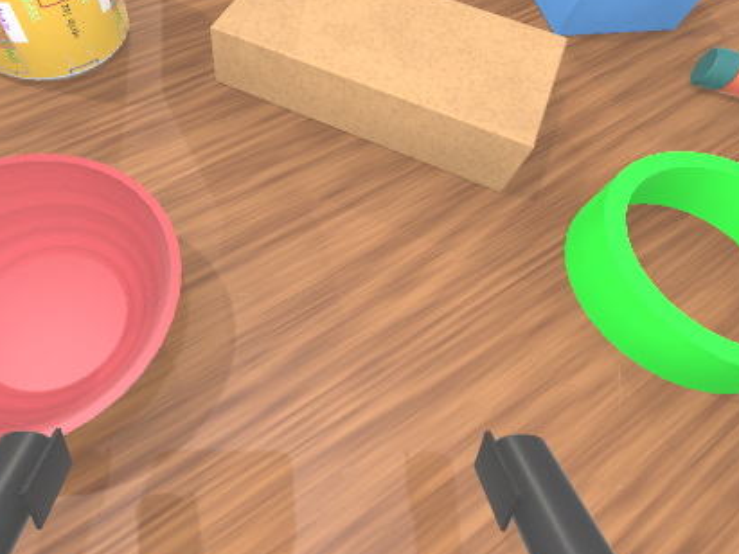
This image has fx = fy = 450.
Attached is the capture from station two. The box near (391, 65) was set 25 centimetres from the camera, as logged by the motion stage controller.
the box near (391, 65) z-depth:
25 centimetres
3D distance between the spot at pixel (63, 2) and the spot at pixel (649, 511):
36 centimetres
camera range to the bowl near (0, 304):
18 centimetres
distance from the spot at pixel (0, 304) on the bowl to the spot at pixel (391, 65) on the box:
23 centimetres
